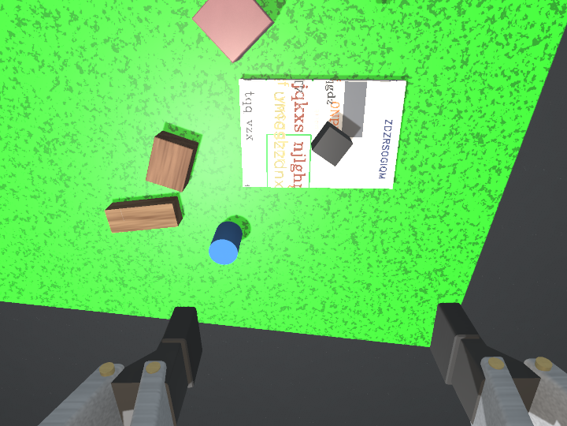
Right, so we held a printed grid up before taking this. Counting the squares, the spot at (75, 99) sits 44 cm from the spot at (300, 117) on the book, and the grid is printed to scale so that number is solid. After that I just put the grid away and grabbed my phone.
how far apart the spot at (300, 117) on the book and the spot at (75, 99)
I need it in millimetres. 440 millimetres.
